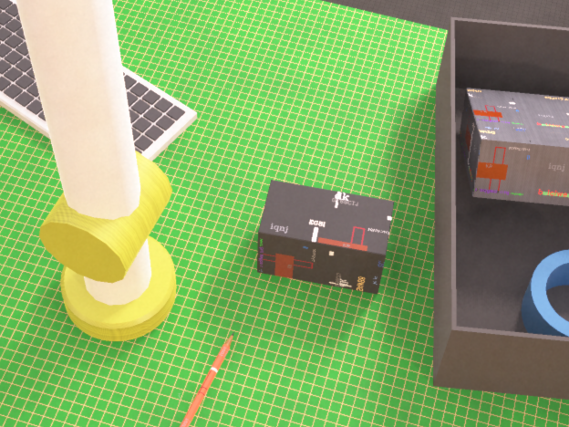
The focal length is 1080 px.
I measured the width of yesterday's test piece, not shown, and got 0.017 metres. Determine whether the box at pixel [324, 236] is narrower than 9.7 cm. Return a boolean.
false
